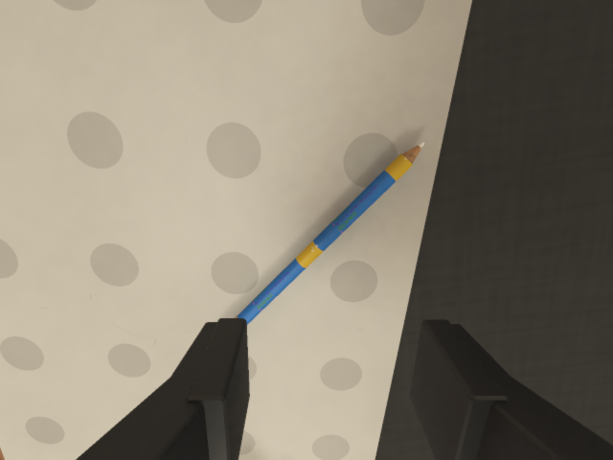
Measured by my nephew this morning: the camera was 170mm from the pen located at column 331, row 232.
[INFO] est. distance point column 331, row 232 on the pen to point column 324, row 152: 42mm
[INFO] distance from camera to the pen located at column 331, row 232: 170mm
